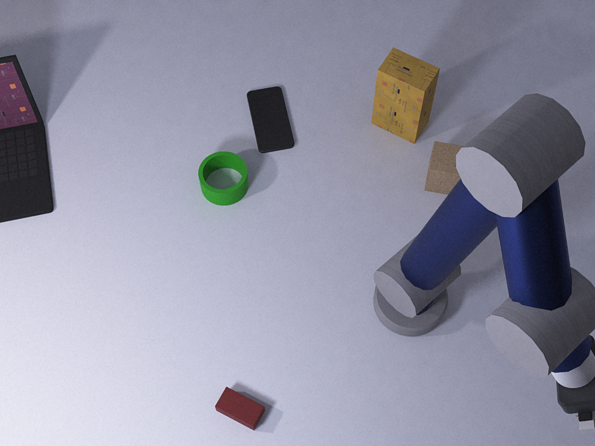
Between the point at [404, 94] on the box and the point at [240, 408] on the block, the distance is 64.2 cm.
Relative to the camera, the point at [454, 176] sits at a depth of 163.1 cm.
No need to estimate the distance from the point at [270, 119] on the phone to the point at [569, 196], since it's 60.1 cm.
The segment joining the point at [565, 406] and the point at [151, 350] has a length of 72.5 cm.
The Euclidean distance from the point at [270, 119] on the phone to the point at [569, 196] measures 60.1 cm.
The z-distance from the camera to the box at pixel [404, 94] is 163.3 cm.
